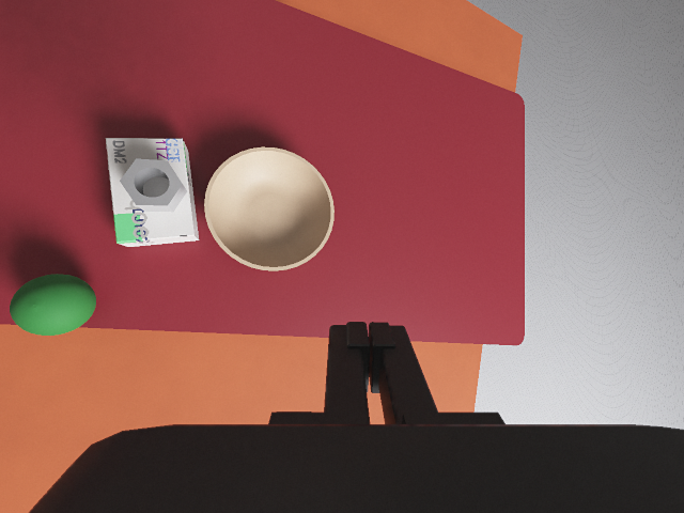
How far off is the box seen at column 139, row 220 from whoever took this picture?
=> roughly 20 cm
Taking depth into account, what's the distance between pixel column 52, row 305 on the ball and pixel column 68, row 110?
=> roughly 15 cm
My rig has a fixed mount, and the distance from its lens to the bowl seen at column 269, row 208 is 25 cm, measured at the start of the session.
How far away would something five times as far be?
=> 125 cm
